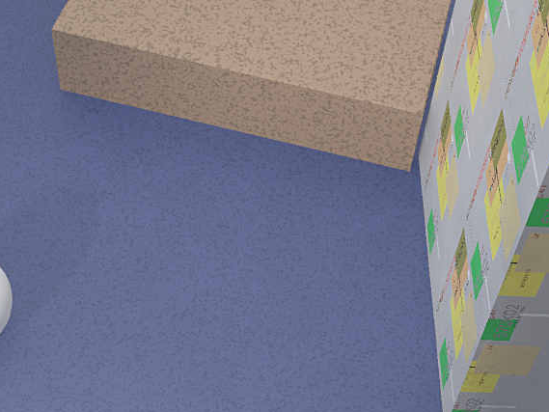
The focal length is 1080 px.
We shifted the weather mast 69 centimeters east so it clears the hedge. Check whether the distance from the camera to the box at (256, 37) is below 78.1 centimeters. yes
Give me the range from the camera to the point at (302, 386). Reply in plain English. Close to 58.4 centimeters.
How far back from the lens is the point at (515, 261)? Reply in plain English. Roughly 44.7 centimeters from the viewpoint.
